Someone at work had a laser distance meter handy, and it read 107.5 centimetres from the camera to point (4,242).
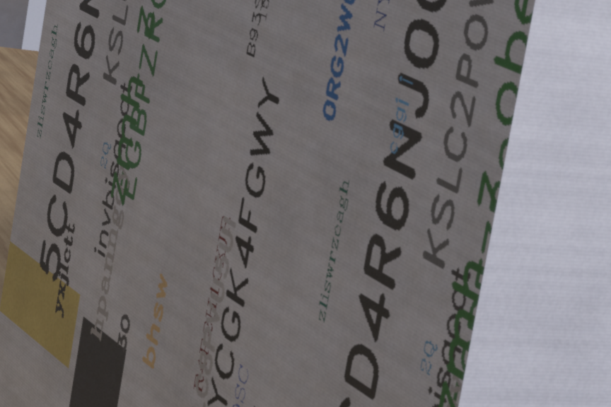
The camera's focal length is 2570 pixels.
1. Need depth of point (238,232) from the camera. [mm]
489
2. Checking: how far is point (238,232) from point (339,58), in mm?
48
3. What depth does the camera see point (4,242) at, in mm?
1075
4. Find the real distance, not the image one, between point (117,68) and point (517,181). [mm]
153
